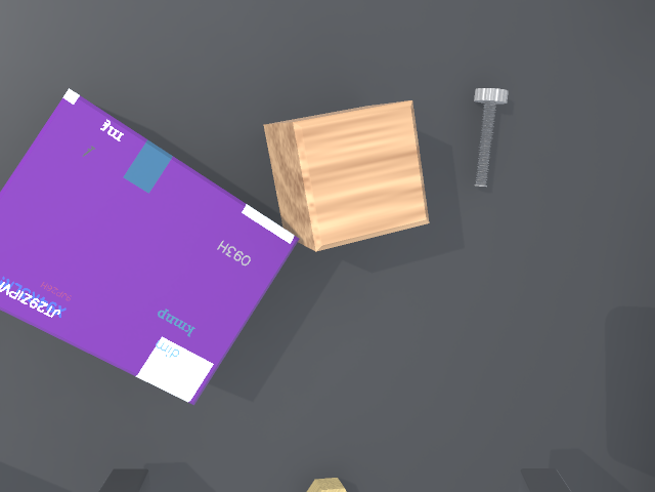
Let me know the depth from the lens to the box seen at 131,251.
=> 143 millimeters
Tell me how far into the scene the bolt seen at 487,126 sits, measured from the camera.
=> 188 millimeters
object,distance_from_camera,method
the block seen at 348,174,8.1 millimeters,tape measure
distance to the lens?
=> I think there's been a mix-up: it looks like 149 millimeters, not 8.1 millimeters.
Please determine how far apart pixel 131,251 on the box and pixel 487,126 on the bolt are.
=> 109 millimeters
